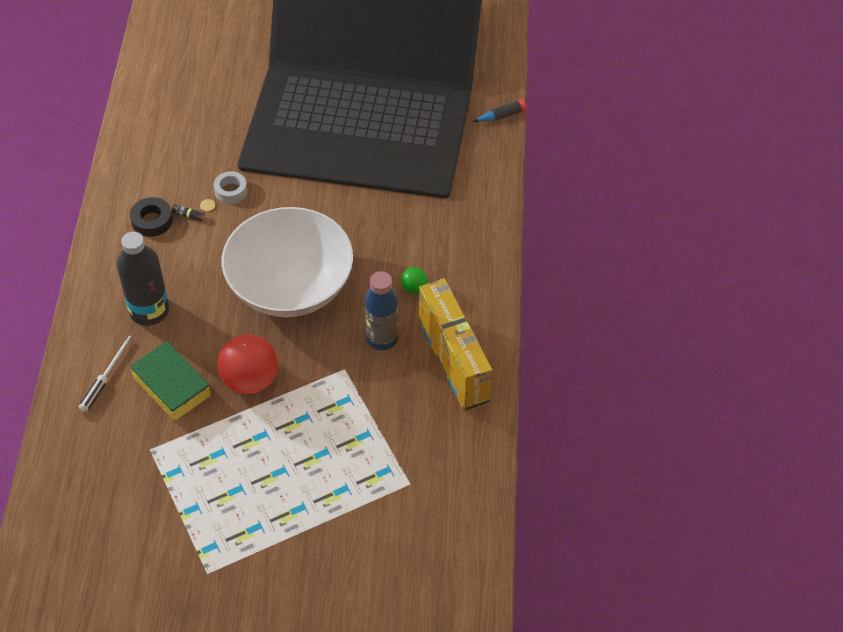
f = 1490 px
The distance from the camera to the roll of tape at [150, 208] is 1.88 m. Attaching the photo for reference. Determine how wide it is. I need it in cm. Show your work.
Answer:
Distance from the camera = 188.0 cm (your figure)
Edge pixels: (131, 222), (170, 212)
Size in pixels = √((170 − 131)² + (222 − 212)²) = 40 px
True size = distance from the camera × size in pixels ÷ focal length = 188.0 × 40 ÷ 1490 = 5.0 cm
